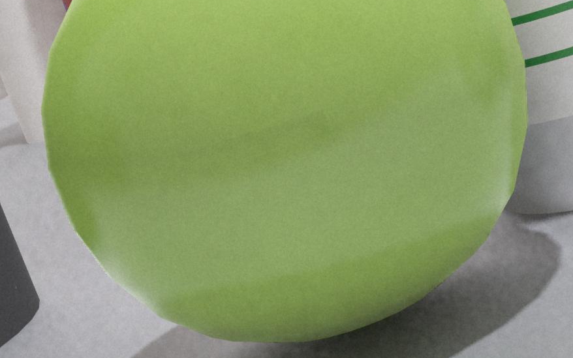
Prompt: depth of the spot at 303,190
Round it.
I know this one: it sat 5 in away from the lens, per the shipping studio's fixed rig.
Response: 5 in

